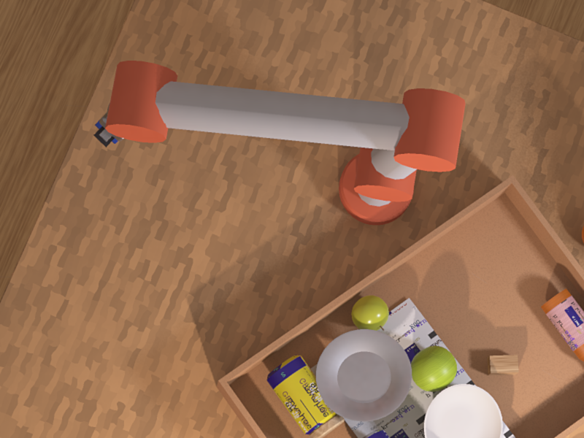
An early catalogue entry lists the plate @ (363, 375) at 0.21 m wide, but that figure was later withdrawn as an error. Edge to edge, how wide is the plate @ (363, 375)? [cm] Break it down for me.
Distance ≈ 385.4 cm
Edges: (316, 375), (411, 375)
Apparent size = 411 − 316 = 95 px
Focal length ≈ 2370 px
True size = distance × apparent size / focal length = 385.4 × 95 / 2370 = 15.4 cm
